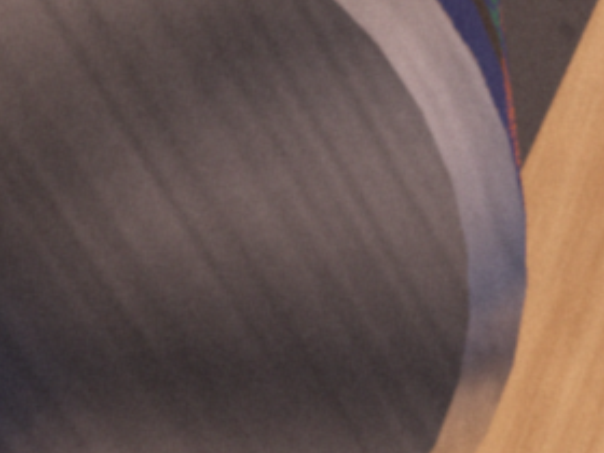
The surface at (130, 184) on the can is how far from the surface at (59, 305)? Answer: 0.01 metres
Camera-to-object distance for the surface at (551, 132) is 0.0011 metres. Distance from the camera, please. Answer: I think there's been a mix-up: it looks like 0.212 metres, not 0.0011 metres.
